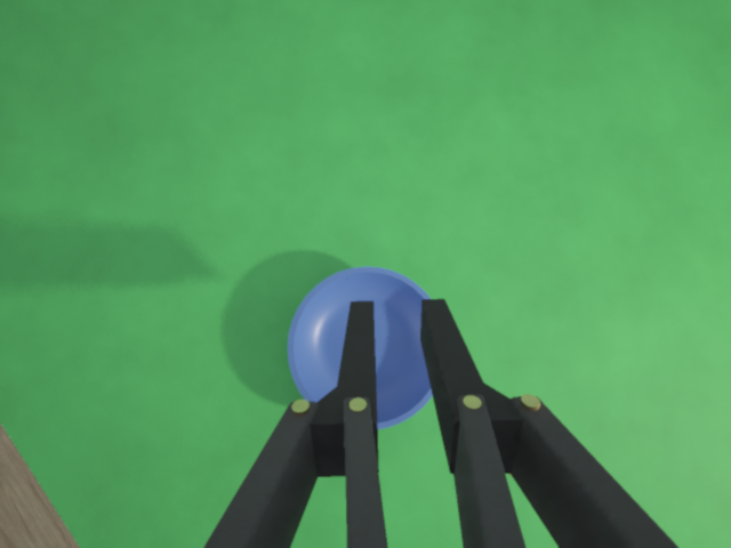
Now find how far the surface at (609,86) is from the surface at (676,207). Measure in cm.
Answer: Around 9.4 cm, point to point.
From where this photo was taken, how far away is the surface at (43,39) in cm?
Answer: 21.9 cm.
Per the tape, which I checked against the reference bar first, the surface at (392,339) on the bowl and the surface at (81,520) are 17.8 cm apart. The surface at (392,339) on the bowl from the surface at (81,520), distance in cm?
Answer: Straight line: 17.8 cm.
